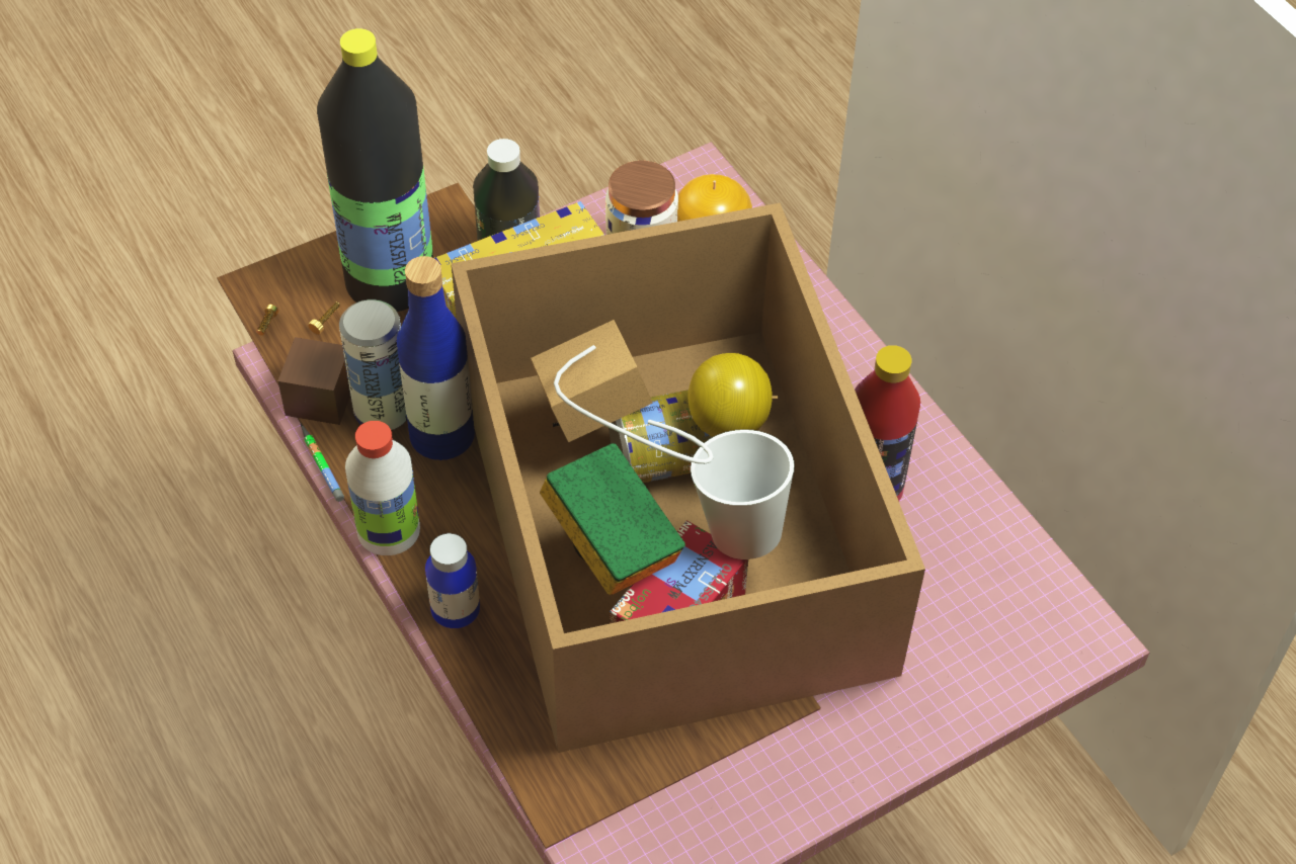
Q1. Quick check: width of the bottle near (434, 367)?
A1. 0.06 m

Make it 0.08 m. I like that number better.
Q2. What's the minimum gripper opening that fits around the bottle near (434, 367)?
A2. 0.06 m

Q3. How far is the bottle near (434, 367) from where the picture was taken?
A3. 1.77 m

